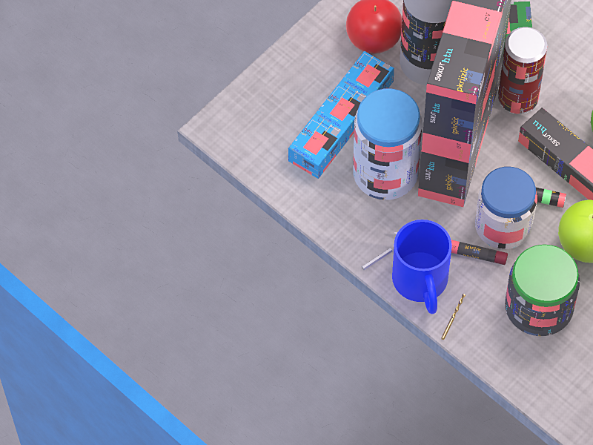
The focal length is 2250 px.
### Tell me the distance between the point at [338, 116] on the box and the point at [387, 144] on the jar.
About 16 cm

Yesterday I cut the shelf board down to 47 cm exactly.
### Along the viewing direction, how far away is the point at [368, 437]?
About 368 cm

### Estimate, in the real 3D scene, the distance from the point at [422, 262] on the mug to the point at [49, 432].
About 58 cm

